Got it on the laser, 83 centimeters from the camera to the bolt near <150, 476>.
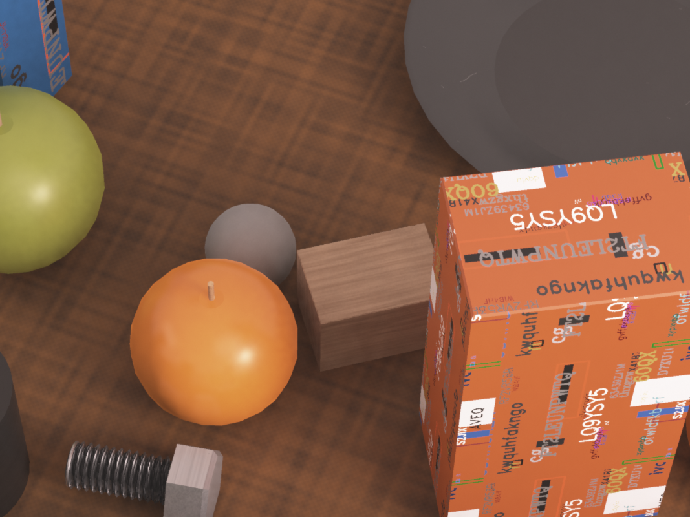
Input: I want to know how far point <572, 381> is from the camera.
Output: Around 75 centimeters
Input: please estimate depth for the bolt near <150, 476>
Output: 83 centimeters
